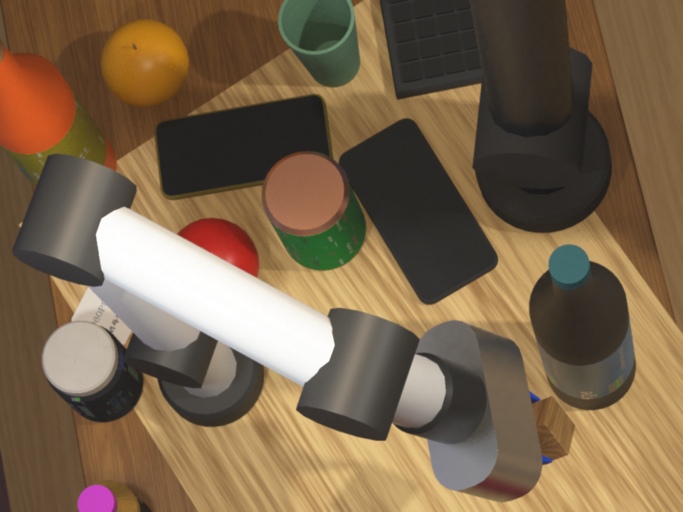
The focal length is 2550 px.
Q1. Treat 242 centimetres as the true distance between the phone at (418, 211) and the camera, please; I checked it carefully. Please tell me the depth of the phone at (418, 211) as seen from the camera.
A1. 242 centimetres.

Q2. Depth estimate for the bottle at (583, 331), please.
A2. 213 centimetres.

